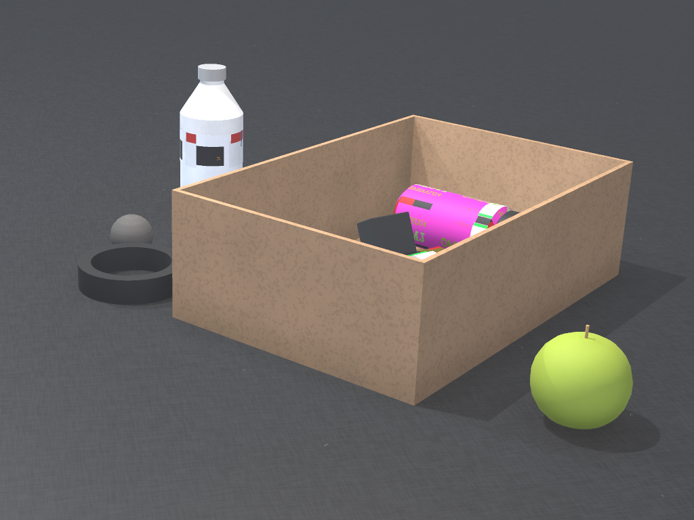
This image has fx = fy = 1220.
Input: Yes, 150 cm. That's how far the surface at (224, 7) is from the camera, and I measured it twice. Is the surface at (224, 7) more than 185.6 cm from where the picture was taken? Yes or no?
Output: no
